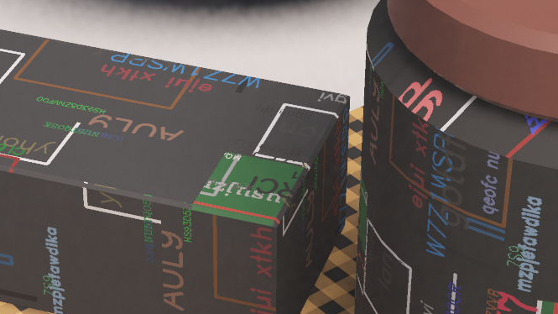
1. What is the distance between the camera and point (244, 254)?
Roughly 352 mm from the viewpoint.
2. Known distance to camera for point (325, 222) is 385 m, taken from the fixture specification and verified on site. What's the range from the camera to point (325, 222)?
That 385 m doesn't fit this picture. I'd estimate 385 mm.
